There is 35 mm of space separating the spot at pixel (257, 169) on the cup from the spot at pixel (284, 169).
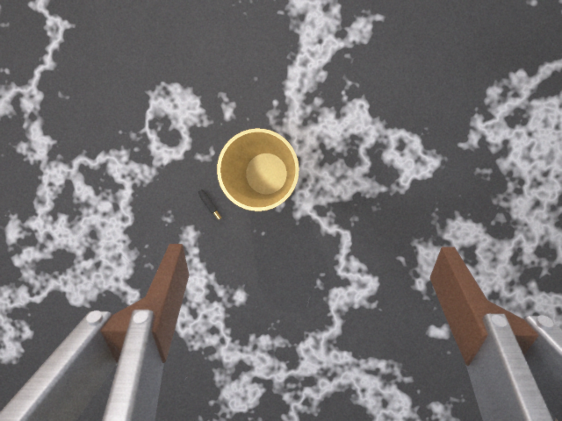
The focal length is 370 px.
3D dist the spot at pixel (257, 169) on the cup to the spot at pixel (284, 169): 35 mm
